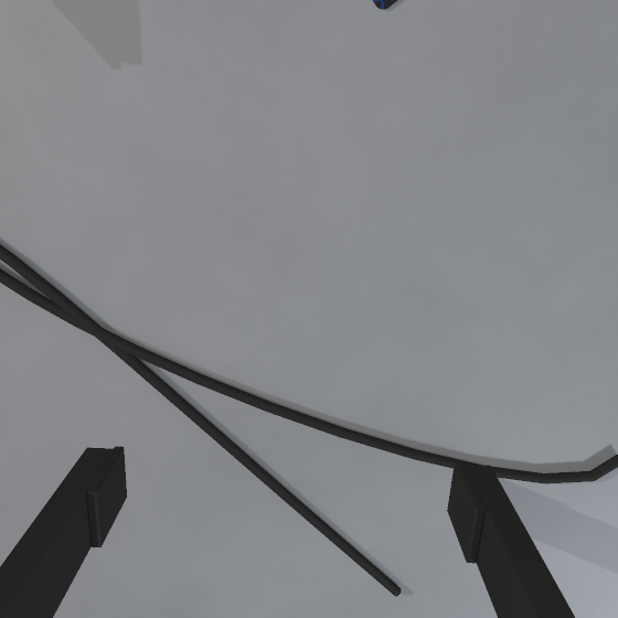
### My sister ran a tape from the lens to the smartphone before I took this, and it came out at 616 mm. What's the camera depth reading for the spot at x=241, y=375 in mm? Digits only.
202

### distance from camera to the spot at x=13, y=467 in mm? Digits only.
212

